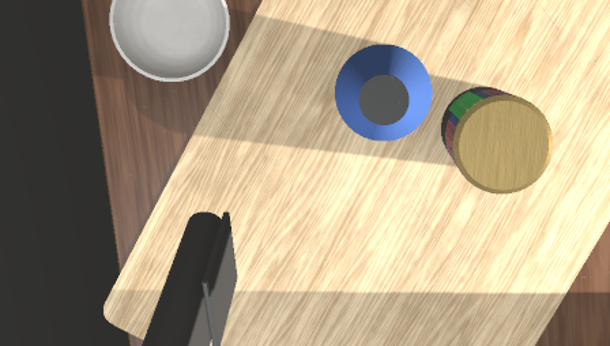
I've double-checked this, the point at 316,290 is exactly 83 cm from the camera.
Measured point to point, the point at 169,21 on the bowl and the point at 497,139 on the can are 38.5 cm apart.
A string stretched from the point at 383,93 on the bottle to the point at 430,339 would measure 40.6 cm.
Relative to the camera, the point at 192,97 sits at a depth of 80.6 cm.
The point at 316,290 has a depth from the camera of 83 cm.
